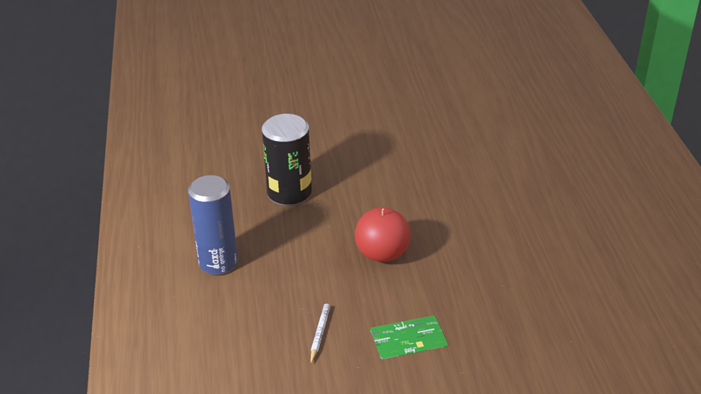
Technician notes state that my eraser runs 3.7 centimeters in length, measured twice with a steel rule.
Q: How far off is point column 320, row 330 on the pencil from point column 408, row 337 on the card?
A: Roughly 11.1 centimeters.
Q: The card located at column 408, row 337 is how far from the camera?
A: About 122.6 centimeters from the camera.
